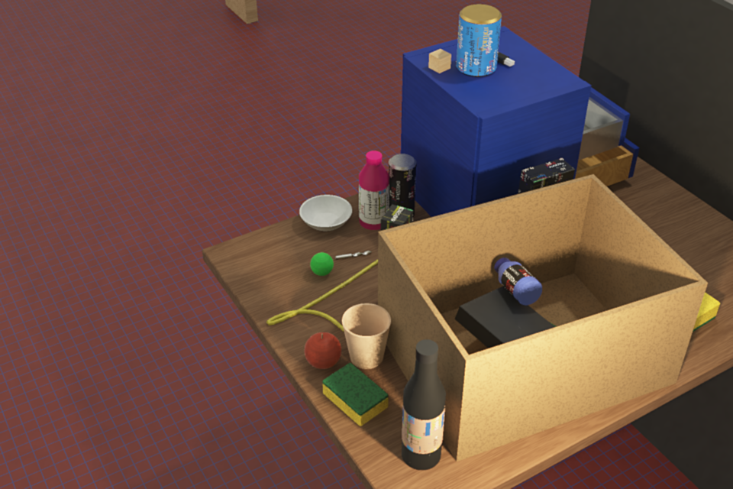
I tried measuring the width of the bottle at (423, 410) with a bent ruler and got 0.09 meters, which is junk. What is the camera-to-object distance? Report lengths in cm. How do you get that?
Actual size ≈ 5.8 cm
Edge pixels: (403, 404), (444, 405)
Apparent size = √((444 - 403)² + (405 - 404)²) = 41 px
Focal length ≈ 910 px
Depth = focal length × actual size / apparent size = 910 × 5.8 / 41 = 128.7 cm
